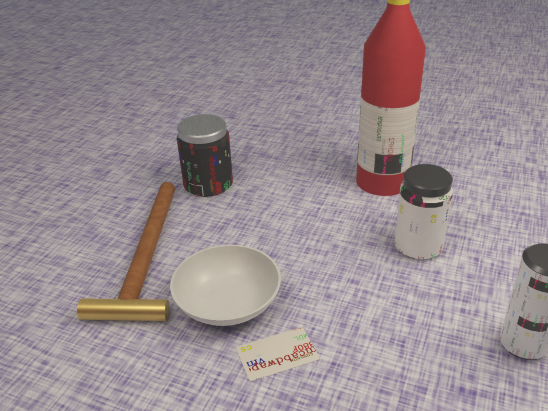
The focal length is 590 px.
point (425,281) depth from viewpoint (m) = 0.784
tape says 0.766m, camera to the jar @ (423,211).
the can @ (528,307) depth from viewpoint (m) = 0.629
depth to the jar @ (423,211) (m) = 0.766
